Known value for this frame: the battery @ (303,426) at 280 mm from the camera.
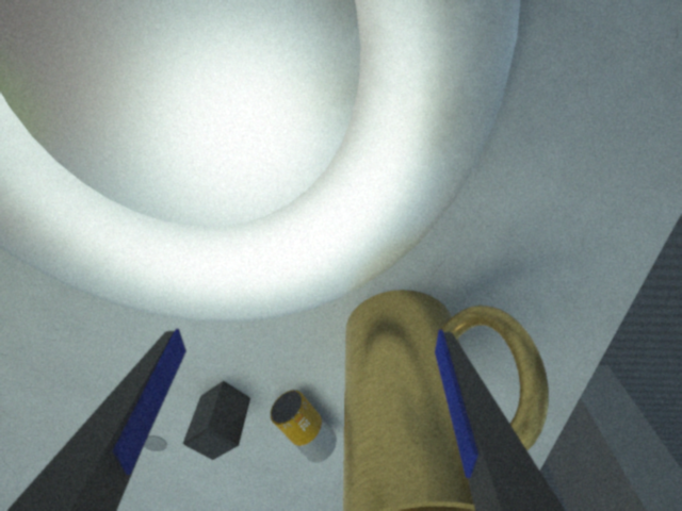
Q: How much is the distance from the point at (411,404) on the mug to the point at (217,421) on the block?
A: about 157 mm
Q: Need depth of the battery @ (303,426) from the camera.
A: 280 mm
